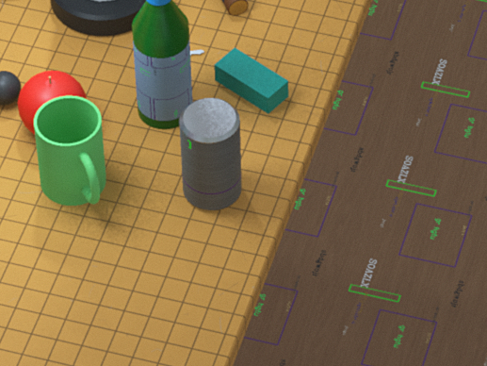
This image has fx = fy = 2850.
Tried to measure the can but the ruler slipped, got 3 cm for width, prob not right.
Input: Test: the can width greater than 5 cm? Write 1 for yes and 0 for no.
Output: 1
